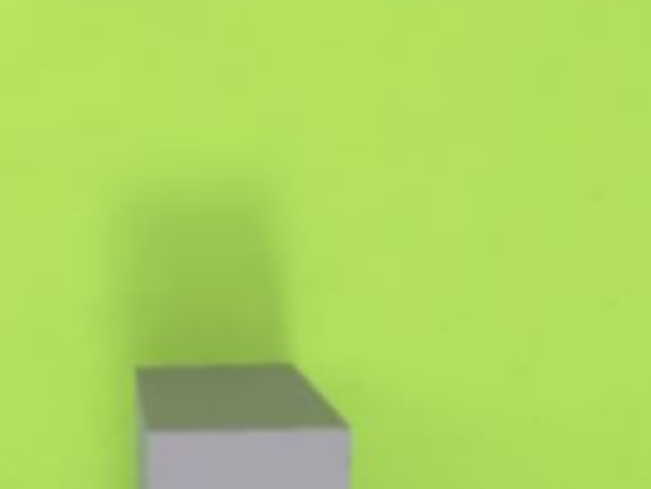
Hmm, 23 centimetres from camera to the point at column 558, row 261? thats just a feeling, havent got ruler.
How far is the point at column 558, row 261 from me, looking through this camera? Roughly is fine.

The camera is 30 centimetres from the point at column 558, row 261.

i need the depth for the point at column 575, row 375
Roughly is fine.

It's roughly 30 centimetres from the lens.

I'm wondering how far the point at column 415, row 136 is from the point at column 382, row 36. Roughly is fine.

Around 3 centimetres.

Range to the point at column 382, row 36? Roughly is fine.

Depth: 29 centimetres.

